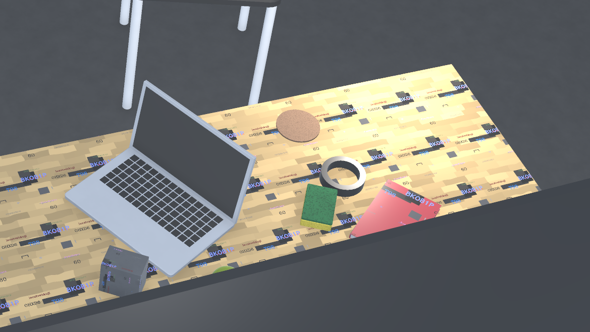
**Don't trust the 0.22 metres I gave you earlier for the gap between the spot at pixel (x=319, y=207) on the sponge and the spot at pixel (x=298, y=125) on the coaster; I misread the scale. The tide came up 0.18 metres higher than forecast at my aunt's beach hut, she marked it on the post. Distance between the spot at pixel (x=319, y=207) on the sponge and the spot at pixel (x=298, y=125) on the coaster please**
0.27 metres.

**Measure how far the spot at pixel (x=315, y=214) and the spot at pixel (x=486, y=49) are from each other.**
1.78 metres.

